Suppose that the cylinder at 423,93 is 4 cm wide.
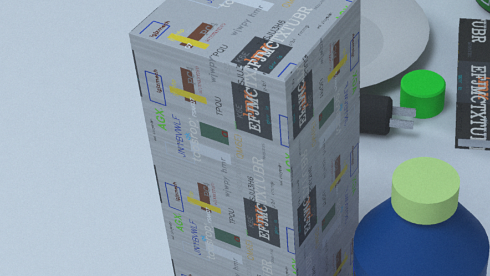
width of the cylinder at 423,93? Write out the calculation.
Actual size ≈ 4.0 cm (as stated)
There's nothing to calculate: the width is 4.0 cm.
